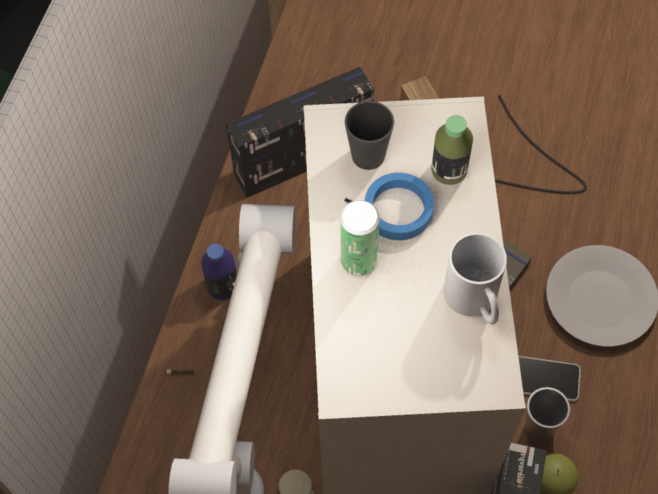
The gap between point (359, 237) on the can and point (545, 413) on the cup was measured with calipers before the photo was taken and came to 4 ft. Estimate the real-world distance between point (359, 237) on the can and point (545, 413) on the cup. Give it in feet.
4 ft
